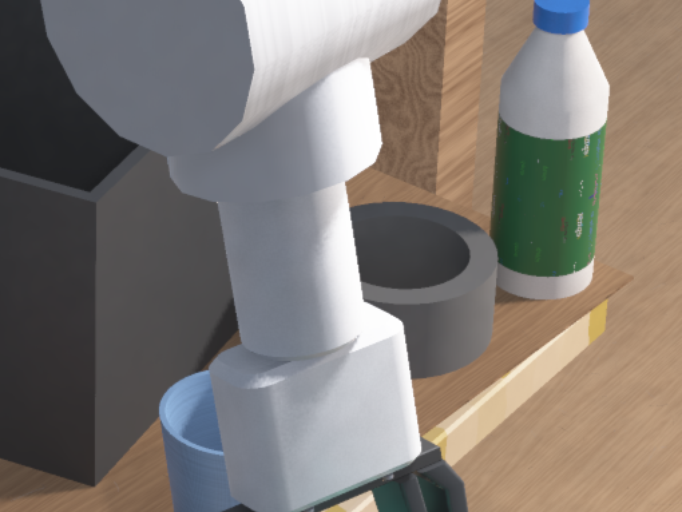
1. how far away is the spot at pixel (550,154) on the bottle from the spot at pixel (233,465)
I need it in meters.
0.73 metres.
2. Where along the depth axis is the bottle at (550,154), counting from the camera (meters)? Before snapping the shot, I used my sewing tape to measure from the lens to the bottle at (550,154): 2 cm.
It looks closer to 2 metres, so I'd double-check that 2 cm.
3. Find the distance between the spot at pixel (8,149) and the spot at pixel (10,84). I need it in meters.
0.04 metres.
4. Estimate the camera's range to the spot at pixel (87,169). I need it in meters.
2.11 metres.
